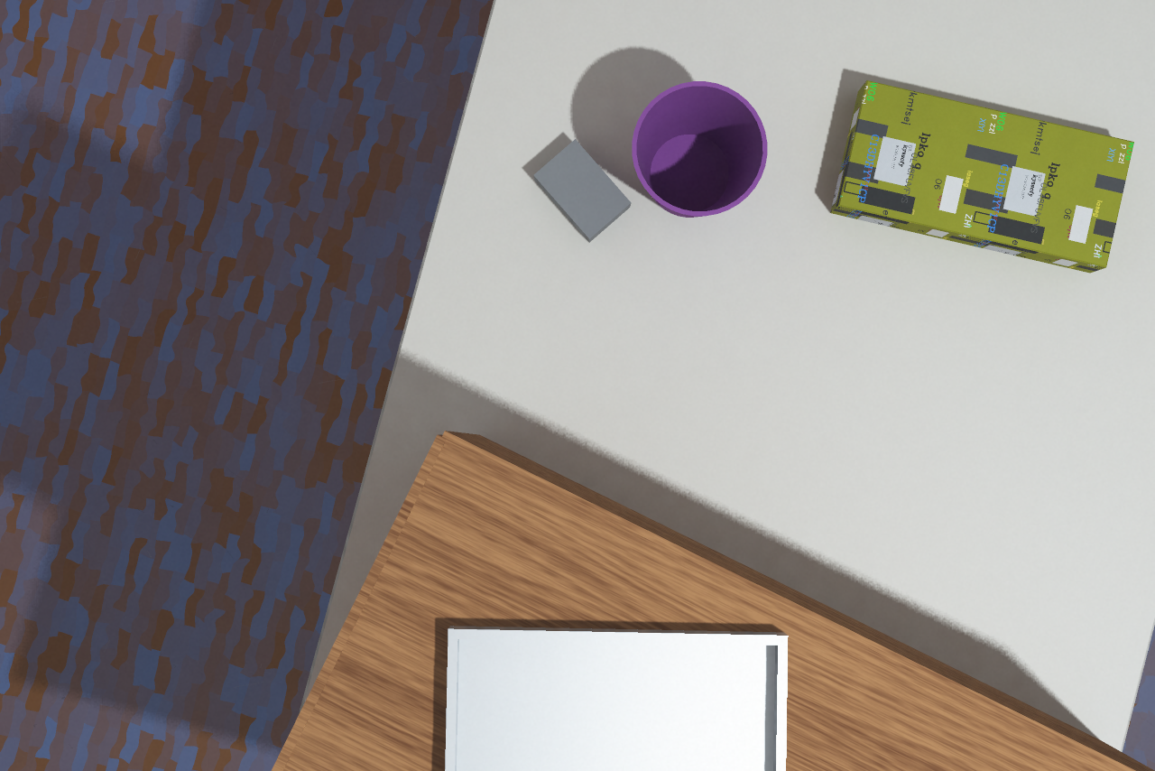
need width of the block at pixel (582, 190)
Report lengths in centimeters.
3.9
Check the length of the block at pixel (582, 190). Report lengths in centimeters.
5.9
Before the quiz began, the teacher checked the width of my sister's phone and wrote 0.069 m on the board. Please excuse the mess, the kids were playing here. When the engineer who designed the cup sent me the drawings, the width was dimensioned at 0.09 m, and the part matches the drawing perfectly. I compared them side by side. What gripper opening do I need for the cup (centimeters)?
9
